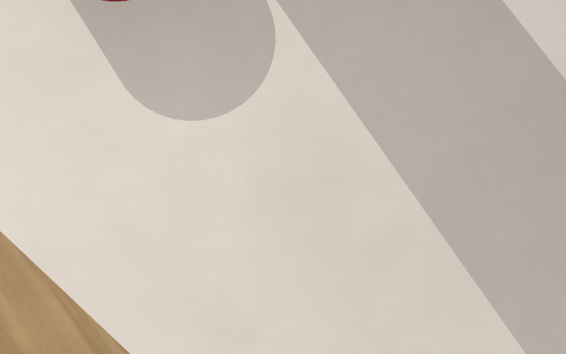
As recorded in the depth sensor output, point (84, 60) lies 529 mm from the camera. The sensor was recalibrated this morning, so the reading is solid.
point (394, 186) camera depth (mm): 525
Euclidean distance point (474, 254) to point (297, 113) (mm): 67
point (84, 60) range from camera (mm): 529
